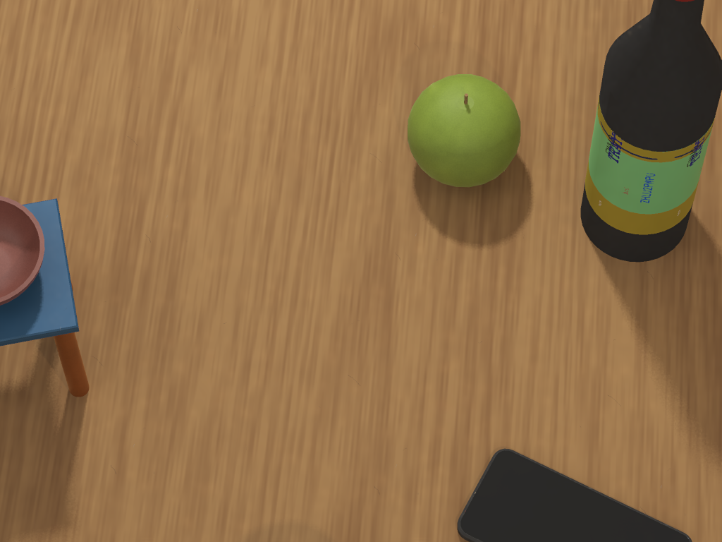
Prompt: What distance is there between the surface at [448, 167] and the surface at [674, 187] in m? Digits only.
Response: 0.16

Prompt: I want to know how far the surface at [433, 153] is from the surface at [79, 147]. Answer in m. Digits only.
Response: 0.26

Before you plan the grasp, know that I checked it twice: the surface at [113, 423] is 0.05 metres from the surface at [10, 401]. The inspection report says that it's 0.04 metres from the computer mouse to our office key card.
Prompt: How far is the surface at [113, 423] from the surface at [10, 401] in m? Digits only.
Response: 0.05

